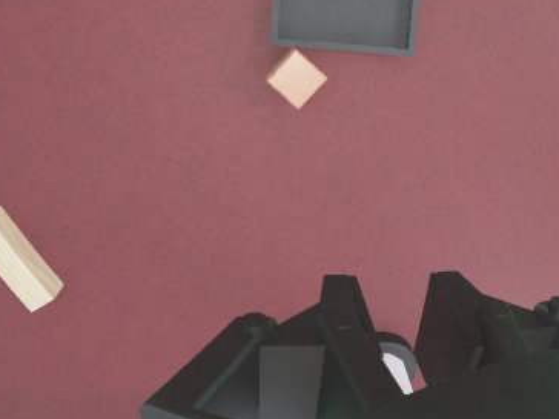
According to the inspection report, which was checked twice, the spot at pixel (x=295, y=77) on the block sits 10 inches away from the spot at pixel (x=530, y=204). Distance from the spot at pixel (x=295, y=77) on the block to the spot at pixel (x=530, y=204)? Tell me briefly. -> It's 10 inches.
